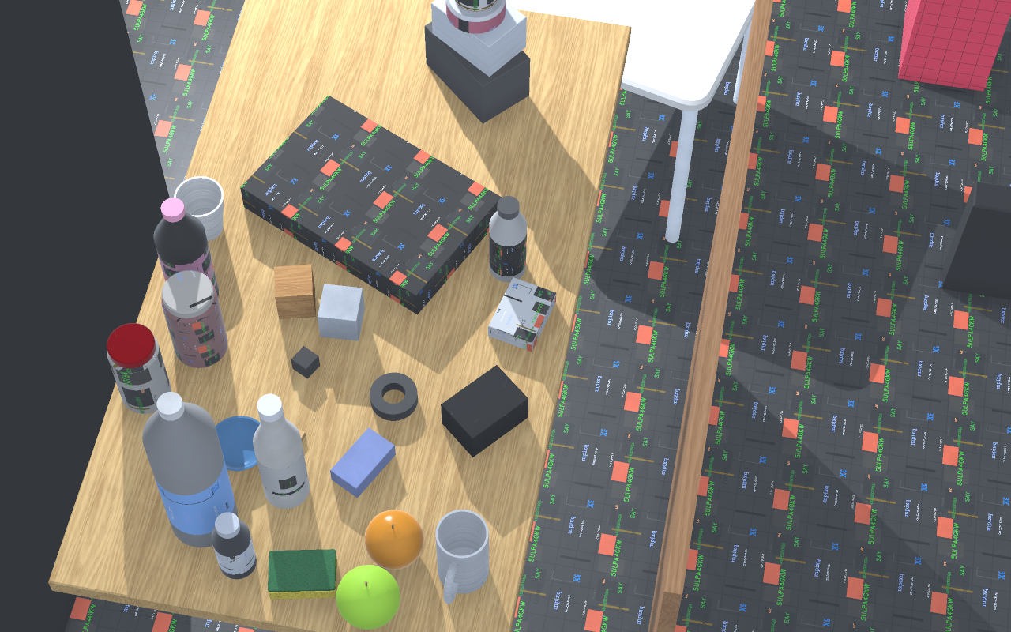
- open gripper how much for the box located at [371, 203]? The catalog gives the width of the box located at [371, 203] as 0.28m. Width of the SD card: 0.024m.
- 0.28m
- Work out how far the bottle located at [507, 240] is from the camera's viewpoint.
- 3.44m
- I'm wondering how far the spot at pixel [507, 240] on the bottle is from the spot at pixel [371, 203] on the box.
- 0.29m
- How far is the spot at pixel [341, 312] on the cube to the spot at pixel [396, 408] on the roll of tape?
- 0.21m
